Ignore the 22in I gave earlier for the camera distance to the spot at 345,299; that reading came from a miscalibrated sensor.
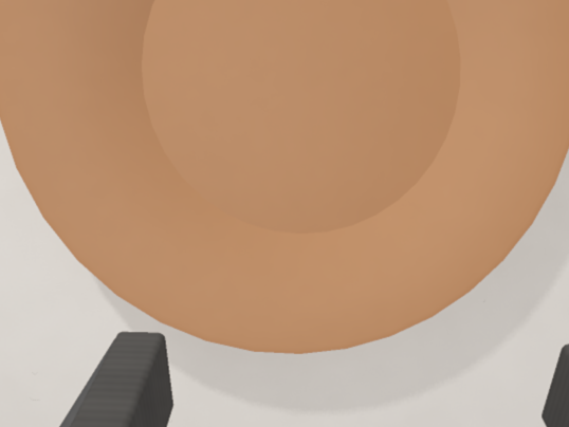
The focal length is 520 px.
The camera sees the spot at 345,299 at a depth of 9in.
